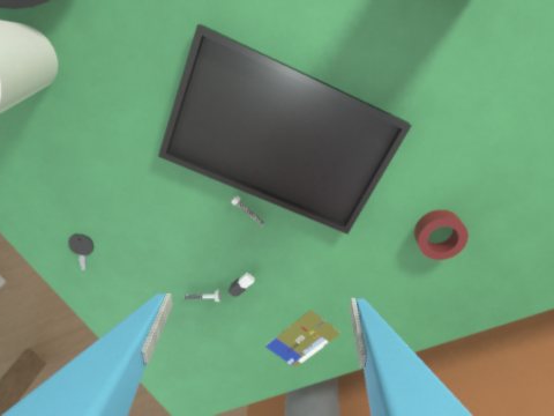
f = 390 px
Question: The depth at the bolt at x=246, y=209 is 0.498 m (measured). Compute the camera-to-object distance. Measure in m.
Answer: 0.498 m

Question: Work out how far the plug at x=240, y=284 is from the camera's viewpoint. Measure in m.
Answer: 0.544 m

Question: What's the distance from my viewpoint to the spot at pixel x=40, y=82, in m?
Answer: 0.418 m

